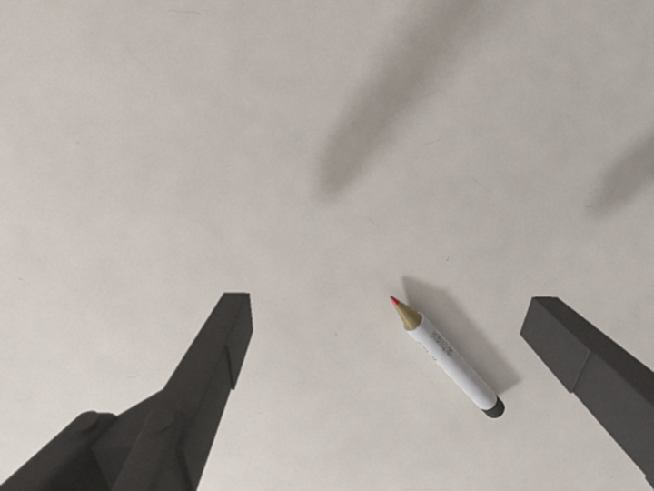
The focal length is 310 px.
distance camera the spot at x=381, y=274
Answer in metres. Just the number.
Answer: 0.143
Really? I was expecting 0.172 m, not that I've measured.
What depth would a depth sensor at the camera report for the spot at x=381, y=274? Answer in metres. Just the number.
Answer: 0.143
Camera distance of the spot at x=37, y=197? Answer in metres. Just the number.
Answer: 0.133
